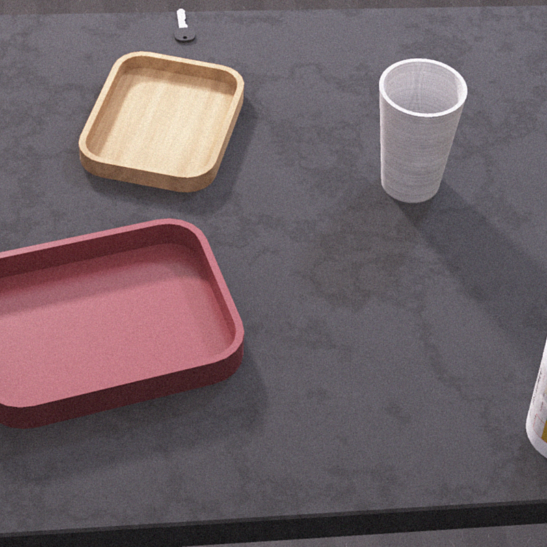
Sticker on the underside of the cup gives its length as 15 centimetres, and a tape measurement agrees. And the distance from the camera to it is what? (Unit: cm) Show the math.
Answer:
Physical span ≈ 15.0 cm (as stated)
Edges: (423, 59), (423, 201)
Span in the image = 201 - 59 = 142 px
Focal length ≈ 1560 px
Depth = focal length * physical span / span in the image = 1560 * 15.0 / 142 = 164.8 cm
